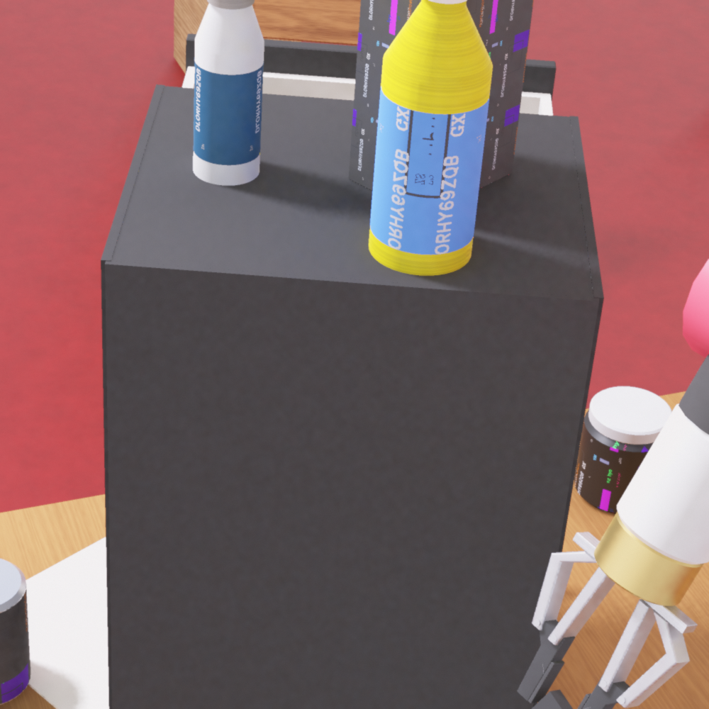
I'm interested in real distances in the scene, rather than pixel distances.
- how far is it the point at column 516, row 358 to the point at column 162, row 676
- 367 millimeters
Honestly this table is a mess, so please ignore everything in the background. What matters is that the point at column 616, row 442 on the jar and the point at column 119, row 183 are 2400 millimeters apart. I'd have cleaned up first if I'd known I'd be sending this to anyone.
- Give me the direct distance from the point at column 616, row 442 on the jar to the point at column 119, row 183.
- 2400 millimeters
